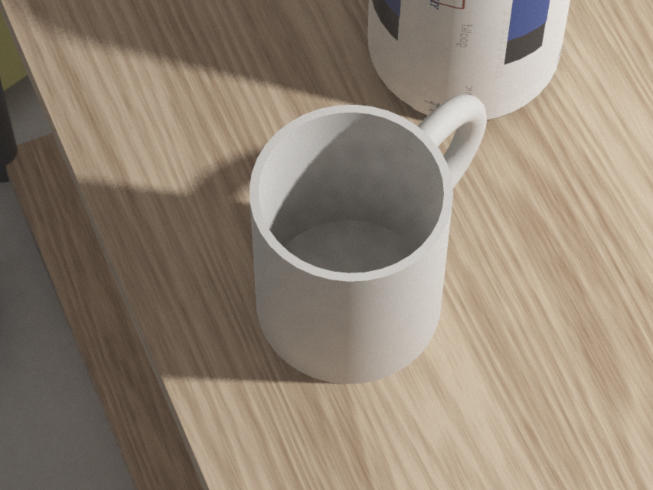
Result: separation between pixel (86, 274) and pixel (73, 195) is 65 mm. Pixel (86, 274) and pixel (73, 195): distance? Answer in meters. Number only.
0.065
